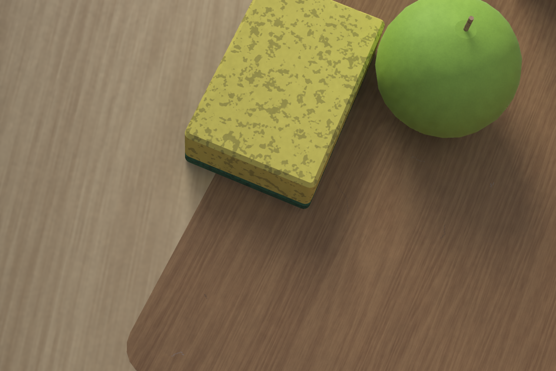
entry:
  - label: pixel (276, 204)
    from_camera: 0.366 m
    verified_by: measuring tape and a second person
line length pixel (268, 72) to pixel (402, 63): 0.054 m
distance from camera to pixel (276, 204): 0.366 m
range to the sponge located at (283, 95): 0.36 m
